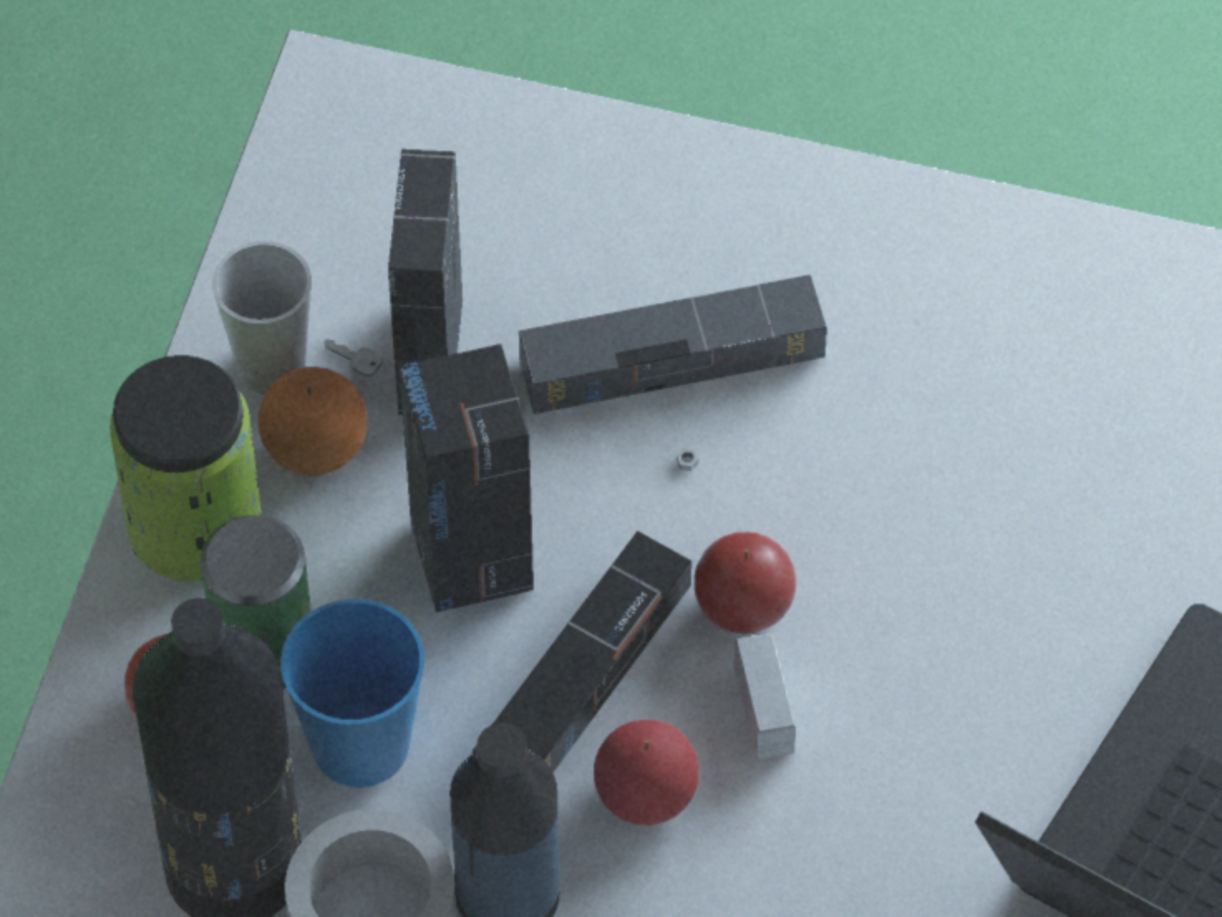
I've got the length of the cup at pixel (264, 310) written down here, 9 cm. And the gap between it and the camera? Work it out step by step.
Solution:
Actual size = 9.0 cm, as given
Opposite edges: (249, 242), (289, 371)
Size in the image = √((289 - 249)² + (371 - 242)²) = 135 px
Focal length ≈ 4680 px
Distance = focal length × actual size / size in the image = 4680 × 9.0 / 135 = 312.0 cm
